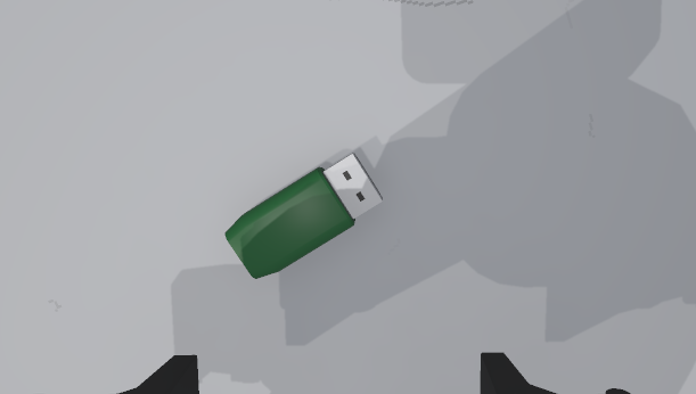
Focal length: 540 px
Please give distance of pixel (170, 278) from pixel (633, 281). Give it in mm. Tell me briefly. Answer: Straight-line distance, pixel (170, 278) to pixel (633, 281): 124 millimeters.
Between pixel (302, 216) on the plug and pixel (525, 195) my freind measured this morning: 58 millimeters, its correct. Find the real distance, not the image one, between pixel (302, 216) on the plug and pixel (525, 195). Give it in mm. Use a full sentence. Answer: A string stretched from pixel (302, 216) on the plug to pixel (525, 195) would measure 58 millimeters.
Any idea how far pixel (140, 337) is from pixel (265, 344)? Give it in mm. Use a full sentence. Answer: The direct distance between pixel (140, 337) and pixel (265, 344) works out to 33 millimeters.
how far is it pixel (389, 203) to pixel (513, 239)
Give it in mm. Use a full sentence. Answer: The vector from pixel (389, 203) to pixel (513, 239) has a length of 34 millimeters.
